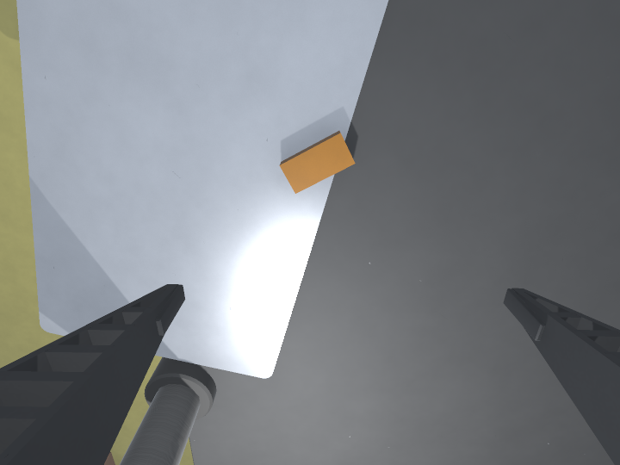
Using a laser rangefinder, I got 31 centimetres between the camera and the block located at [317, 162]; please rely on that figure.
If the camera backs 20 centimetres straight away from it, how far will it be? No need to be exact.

51 centimetres

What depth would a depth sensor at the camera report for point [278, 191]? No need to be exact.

Approx. 34 centimetres

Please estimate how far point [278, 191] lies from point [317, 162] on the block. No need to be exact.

Approx. 5 centimetres

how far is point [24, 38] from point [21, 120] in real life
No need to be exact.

Approx. 89 centimetres

